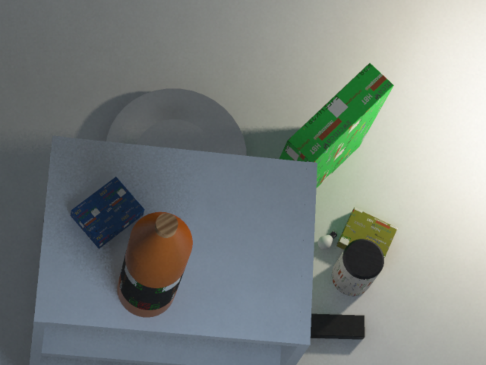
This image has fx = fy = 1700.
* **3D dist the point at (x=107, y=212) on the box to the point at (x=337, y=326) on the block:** 0.58 m.
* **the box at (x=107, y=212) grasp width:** 0.09 m.
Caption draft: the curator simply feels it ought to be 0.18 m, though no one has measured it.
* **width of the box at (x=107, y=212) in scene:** 0.09 m.
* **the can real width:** 0.07 m.
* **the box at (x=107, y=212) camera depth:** 2.58 m.
